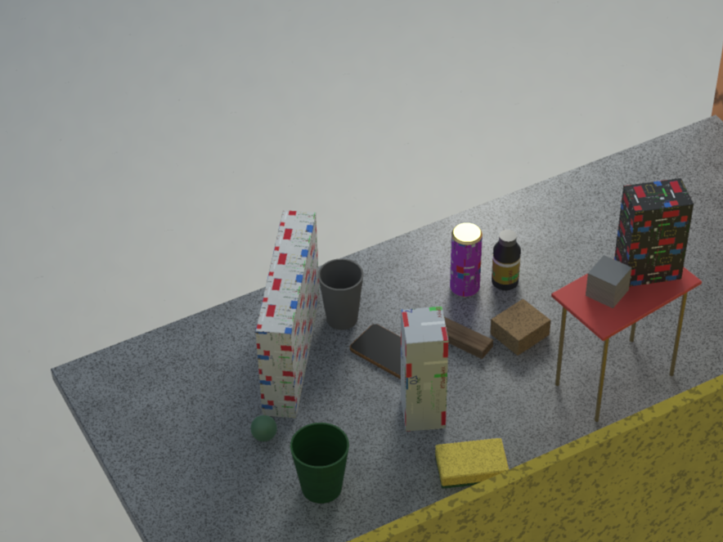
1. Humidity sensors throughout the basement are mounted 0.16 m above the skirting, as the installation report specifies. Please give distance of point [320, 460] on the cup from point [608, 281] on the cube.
0.53 m
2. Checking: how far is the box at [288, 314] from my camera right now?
2.66 m
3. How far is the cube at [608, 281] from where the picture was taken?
2.61 m
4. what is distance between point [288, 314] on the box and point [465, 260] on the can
0.39 m
